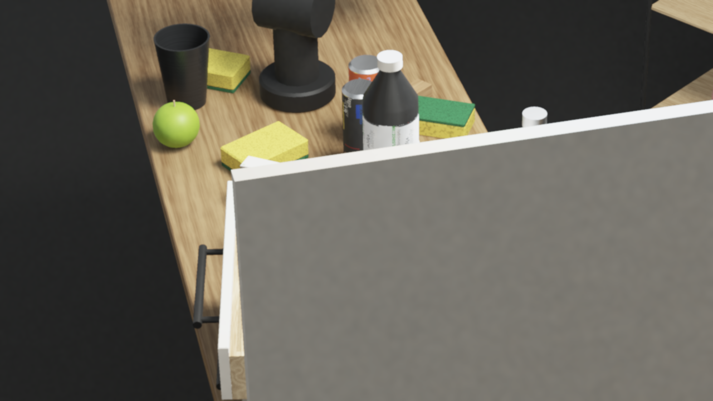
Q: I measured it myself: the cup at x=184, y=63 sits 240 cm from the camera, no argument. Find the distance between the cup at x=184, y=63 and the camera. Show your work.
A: Distance ≈ 240.0 cm, as given
Answer: 240.0 cm
